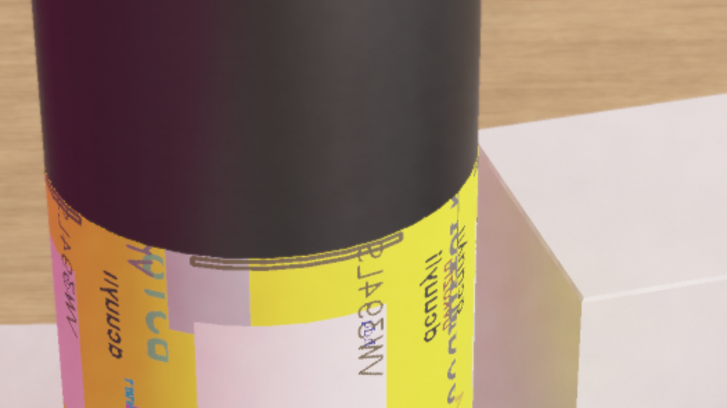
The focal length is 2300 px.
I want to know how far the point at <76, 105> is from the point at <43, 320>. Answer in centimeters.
Roughly 135.7 centimeters.
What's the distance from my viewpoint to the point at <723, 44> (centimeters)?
Roughly 215.9 centimeters.
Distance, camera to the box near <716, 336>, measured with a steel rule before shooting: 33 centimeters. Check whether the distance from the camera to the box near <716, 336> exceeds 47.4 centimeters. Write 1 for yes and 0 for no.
0
